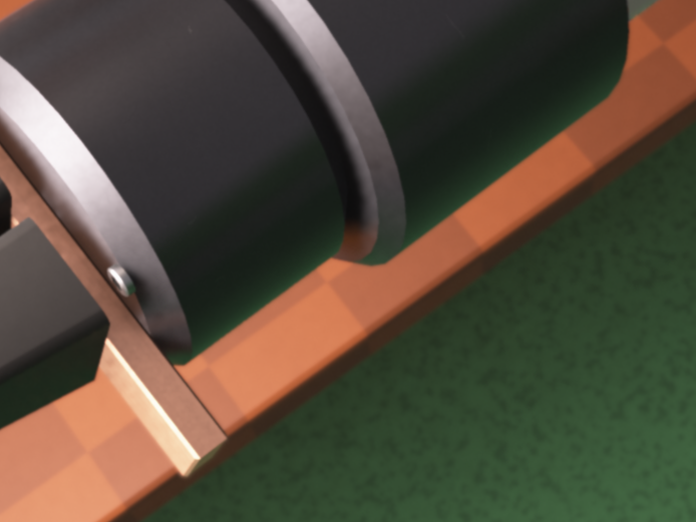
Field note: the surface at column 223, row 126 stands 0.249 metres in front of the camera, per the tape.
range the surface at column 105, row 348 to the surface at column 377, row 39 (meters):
0.066
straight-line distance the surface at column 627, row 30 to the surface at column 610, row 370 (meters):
1.111
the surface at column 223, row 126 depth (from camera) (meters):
0.249
